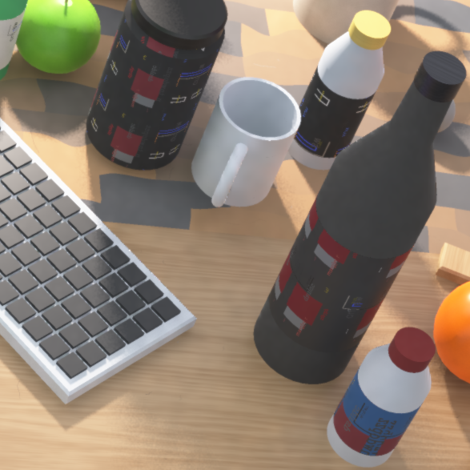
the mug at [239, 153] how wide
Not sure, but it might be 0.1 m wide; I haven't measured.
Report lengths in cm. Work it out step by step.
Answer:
Distance from the camera ≈ 158.8 cm
Endpoints: (206, 127), (282, 161)
Apparent span = sqrt((282 - 206)^2 + (161 - 127)^2) = 83 px
Focal length ≈ 2050 px
Actual span = distance from the camera * apparent span / focal length = 158.8 * 83 / 2050 = 6.4 cm
